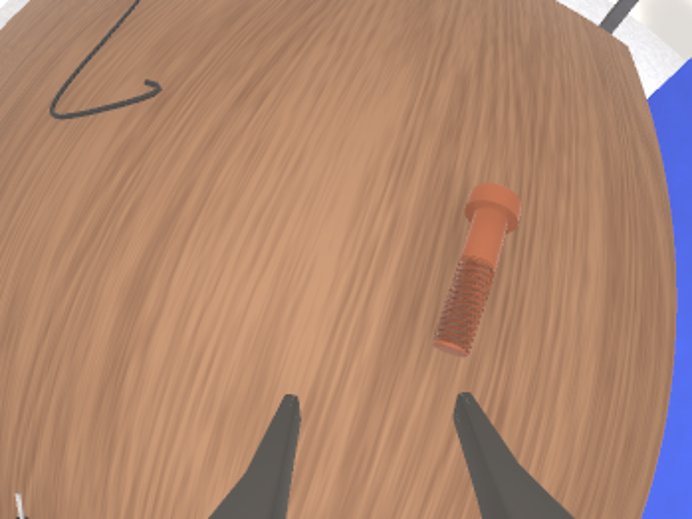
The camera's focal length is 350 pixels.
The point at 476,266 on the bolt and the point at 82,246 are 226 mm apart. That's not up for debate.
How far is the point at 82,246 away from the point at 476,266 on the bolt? 226 mm.
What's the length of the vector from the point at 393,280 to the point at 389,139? 91 mm.
